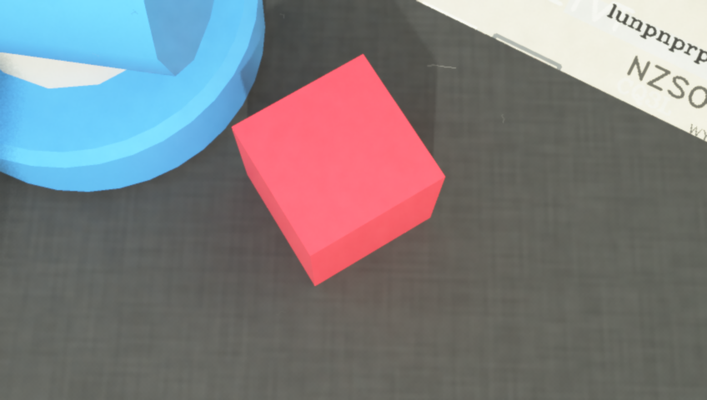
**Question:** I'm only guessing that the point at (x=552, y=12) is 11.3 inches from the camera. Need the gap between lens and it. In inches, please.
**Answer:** About 13.5 inches.

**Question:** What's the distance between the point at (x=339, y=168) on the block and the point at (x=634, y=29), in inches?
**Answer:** About 5.6 inches.

